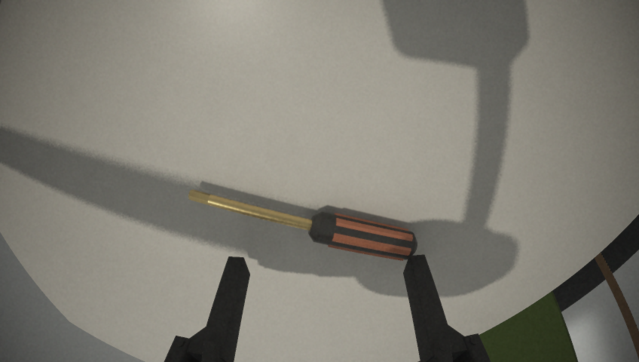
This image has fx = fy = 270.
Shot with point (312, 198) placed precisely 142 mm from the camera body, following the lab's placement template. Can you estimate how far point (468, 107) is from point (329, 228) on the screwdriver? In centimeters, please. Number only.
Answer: 8.7
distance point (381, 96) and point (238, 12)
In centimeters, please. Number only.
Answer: 6.6
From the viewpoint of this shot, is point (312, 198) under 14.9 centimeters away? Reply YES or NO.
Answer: YES
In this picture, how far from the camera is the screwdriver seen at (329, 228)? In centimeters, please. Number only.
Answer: 13.4
